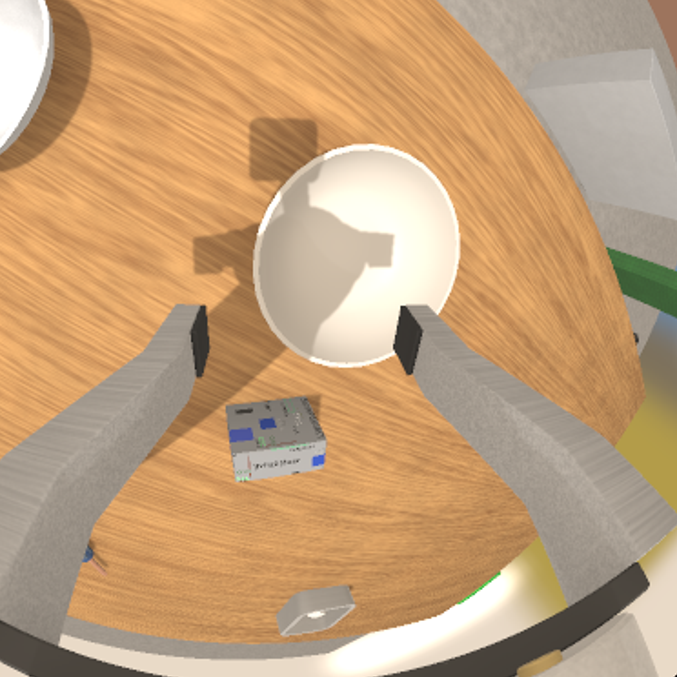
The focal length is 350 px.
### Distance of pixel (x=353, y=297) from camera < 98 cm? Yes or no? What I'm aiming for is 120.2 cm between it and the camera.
Yes

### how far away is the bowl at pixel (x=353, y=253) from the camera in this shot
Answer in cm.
23 cm

